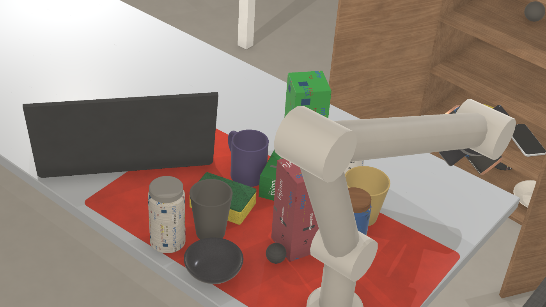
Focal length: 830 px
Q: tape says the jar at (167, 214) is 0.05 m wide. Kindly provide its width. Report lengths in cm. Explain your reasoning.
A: Actual size ≈ 5.0 cm (given)
No estimate is needed, so the answer is 5.0 cm.
